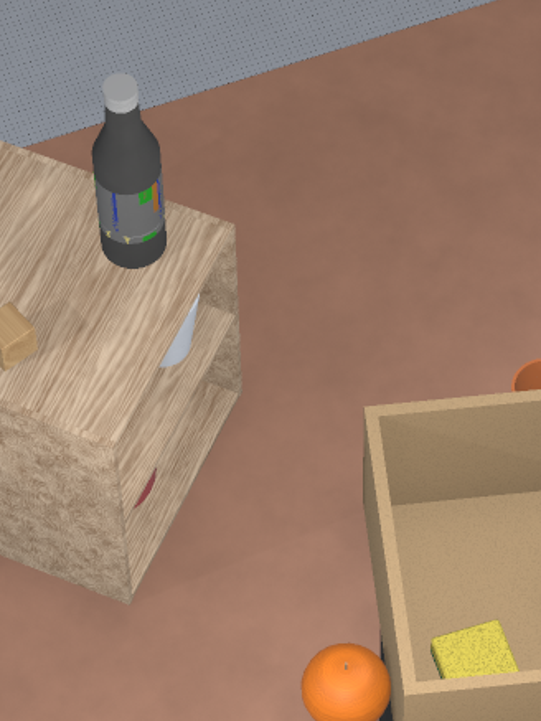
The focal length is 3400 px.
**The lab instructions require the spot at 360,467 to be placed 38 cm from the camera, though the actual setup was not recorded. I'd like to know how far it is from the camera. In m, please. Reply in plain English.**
Looks like 3.3 m.

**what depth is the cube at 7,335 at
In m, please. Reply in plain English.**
It's roughly 3 m from the lens.

